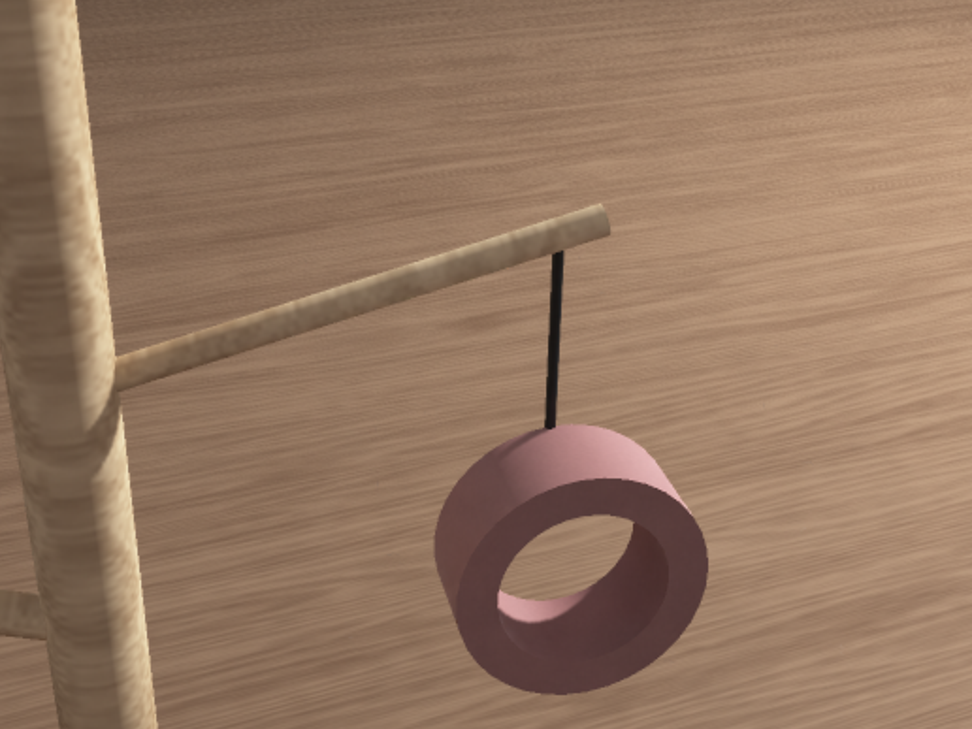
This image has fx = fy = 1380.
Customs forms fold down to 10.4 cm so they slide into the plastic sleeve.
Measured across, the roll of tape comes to 4.5 cm.
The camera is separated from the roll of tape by 26.3 cm.
